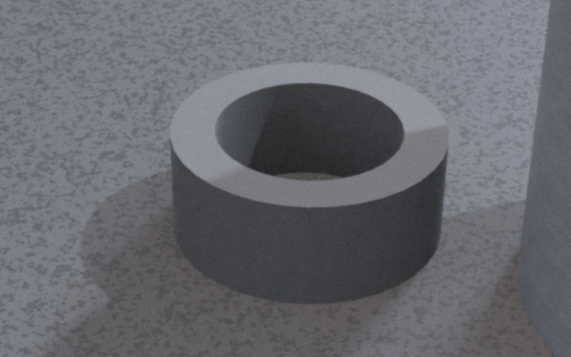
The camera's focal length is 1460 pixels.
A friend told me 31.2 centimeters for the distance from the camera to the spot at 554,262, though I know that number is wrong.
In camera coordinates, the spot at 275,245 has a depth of 23.1 centimeters.
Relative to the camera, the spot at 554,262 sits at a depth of 22.1 centimeters.
